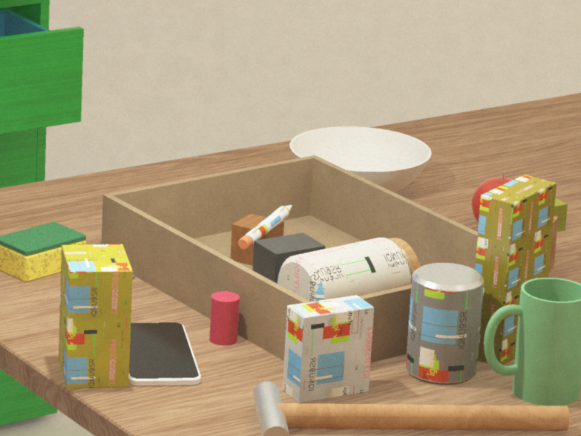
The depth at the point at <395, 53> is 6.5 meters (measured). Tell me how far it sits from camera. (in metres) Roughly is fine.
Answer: 6.5 meters
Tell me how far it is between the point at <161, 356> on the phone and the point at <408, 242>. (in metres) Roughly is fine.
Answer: About 0.4 meters
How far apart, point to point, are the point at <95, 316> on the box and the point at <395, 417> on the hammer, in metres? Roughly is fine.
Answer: About 0.3 meters
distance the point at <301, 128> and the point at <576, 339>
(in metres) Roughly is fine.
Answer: About 3.1 meters
